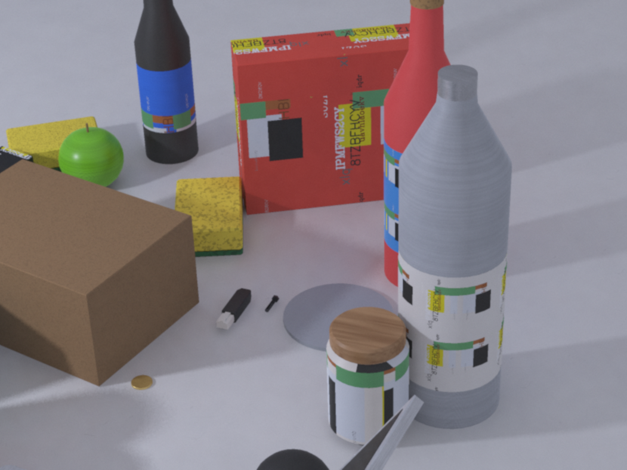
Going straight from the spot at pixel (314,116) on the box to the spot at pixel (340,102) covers 0.03 metres.
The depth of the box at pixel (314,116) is 1.444 metres.
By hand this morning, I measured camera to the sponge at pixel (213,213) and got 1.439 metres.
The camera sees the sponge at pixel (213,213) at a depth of 1.439 metres.
